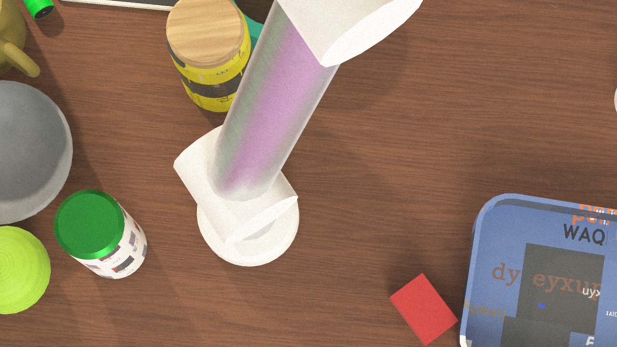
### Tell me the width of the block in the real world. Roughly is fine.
3 cm

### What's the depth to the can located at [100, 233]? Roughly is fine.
107 cm

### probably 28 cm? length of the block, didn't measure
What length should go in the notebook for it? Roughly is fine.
5 cm

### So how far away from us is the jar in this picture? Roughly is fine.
107 cm

